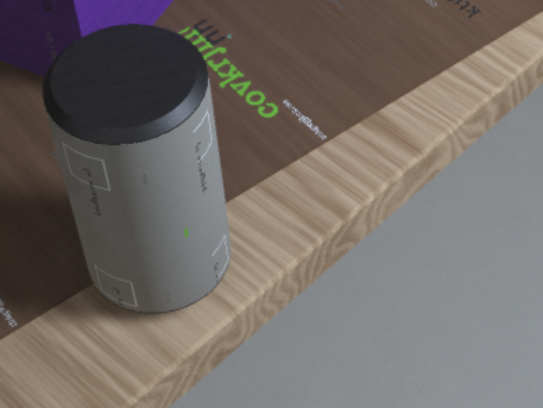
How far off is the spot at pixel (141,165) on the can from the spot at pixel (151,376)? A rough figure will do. 11 centimetres
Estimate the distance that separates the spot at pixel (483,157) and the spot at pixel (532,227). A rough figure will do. 11 centimetres
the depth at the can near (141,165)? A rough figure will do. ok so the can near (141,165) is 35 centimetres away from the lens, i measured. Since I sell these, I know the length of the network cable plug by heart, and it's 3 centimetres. 35 centimetres
